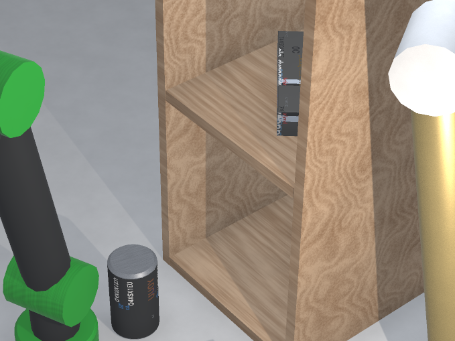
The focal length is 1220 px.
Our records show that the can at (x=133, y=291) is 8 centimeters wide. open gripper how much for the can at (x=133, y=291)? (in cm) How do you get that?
Physical size ≈ 8.0 cm (as stated)
Answer: 8.0 cm
